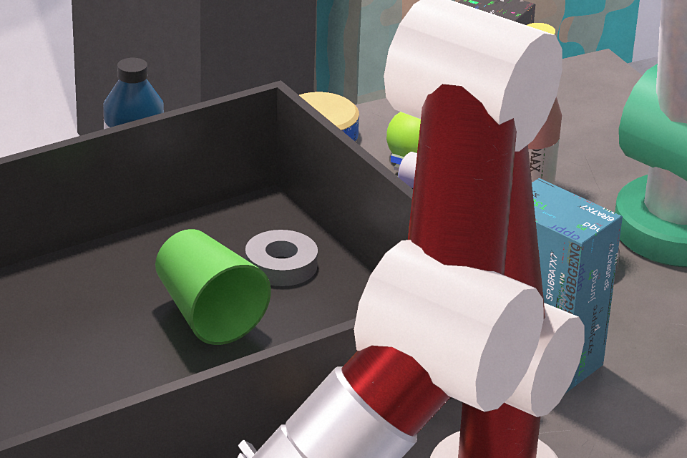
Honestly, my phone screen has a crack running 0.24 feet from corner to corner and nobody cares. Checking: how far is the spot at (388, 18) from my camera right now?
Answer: 11.3 feet
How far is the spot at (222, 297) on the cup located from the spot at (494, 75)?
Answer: 2.1 feet
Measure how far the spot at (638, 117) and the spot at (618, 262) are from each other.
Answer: 0.5 feet
